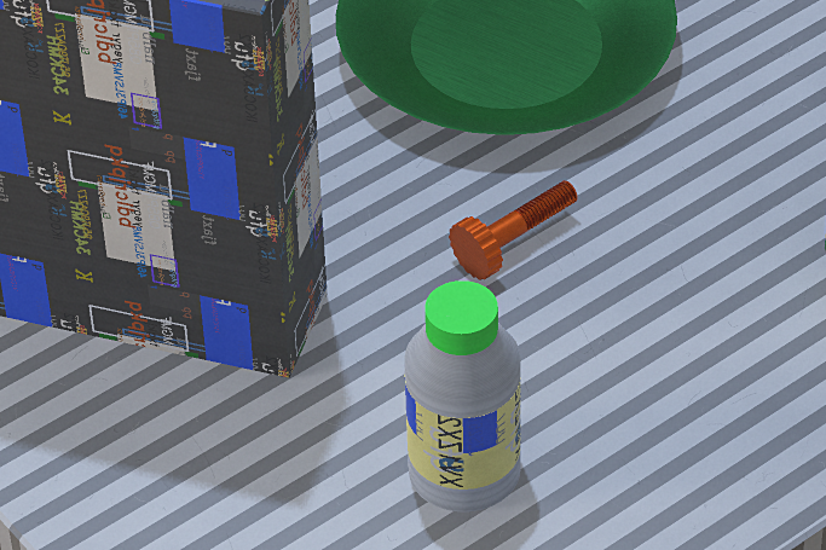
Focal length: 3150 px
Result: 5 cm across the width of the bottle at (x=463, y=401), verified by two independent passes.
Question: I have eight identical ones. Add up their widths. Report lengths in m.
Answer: 0.4 m

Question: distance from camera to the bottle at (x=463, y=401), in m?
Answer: 1.36 m

